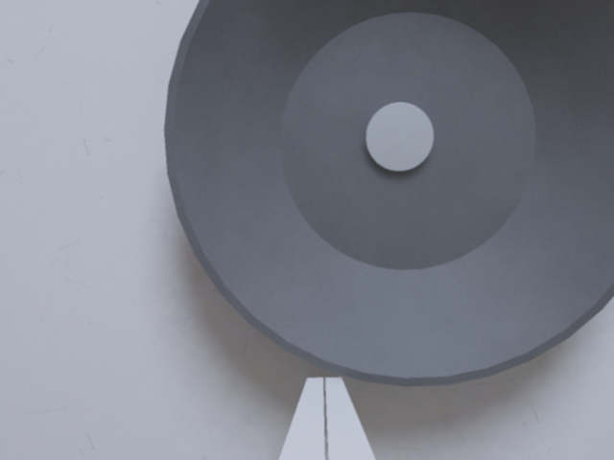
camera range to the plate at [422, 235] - 0.178 m.
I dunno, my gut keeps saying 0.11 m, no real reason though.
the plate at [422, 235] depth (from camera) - 0.178 m.
